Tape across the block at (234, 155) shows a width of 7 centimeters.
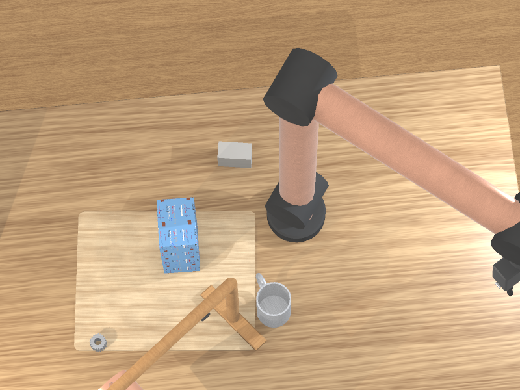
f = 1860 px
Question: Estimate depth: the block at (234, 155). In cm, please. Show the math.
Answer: Actual size ≈ 7.0 cm (given)
Edges: (218, 153), (252, 155)
Size in the image = sqrt((252 - 218)^2 + (155 - 153)^2) = 34 px
Depth = focal length * actual size / size in the image = 1860 * 7.0 / 34 = 382.9 cm
